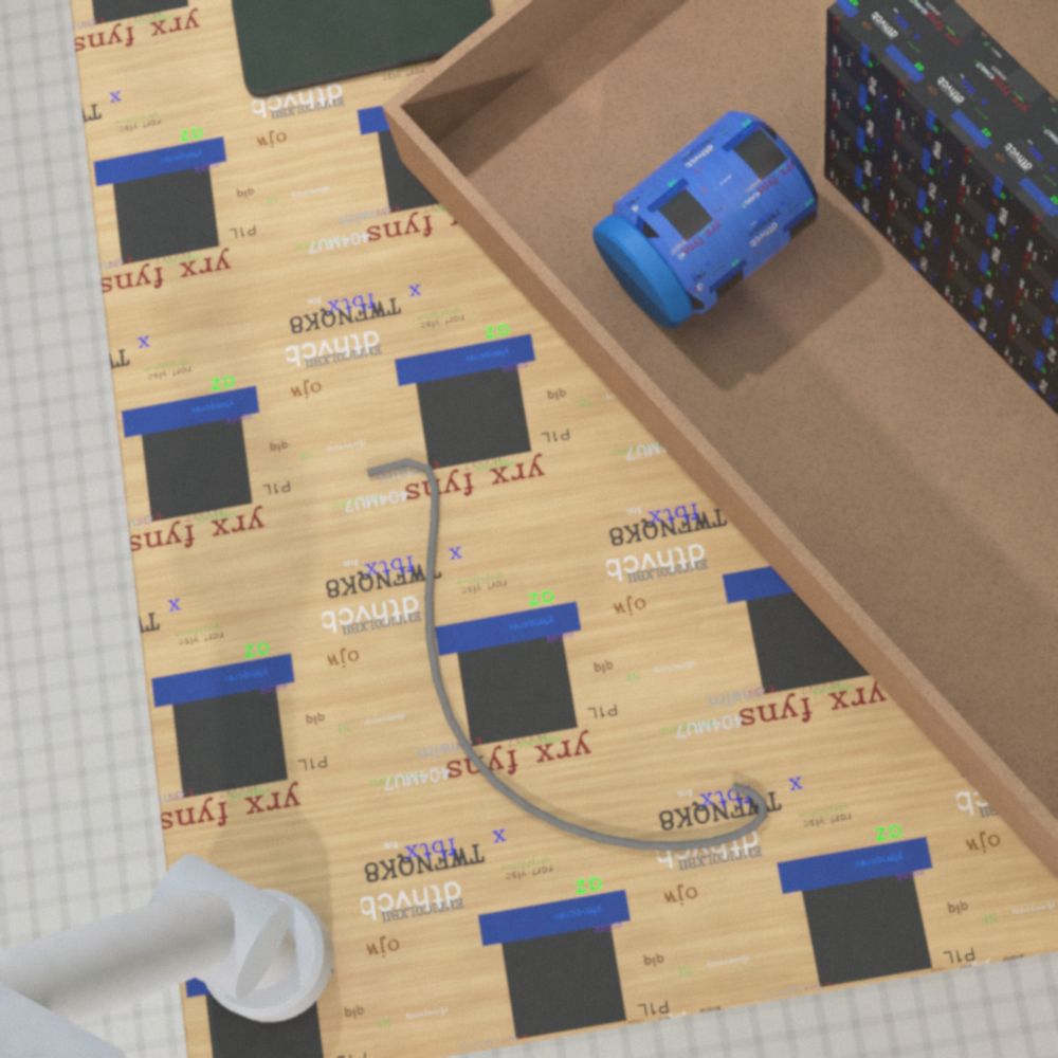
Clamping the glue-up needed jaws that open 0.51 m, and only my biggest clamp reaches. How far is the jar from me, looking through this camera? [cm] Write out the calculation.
True size ≈ 12.7 cm
Edges: (622, 287), (790, 150)
Size in the image = √((790 - 622)² + (287 - 150)²) = 217 px
Focal length ≈ 2410 px
Distance from the camera = focal length · true size / size in the image = 2410 · 12.7 / 217 = 141.0 cm
